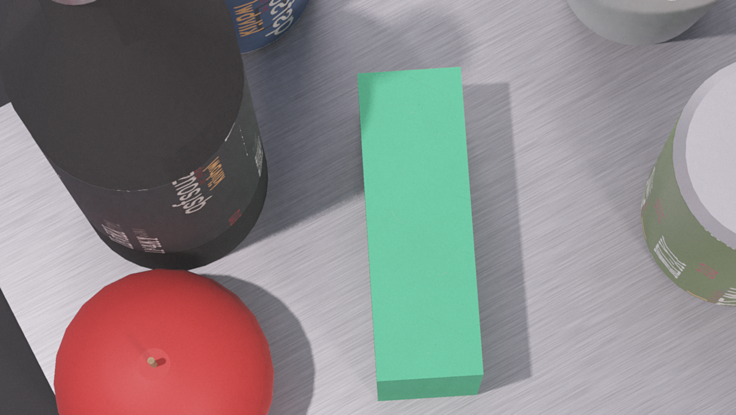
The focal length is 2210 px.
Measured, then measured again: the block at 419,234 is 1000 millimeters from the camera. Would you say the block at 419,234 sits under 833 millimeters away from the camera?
No.
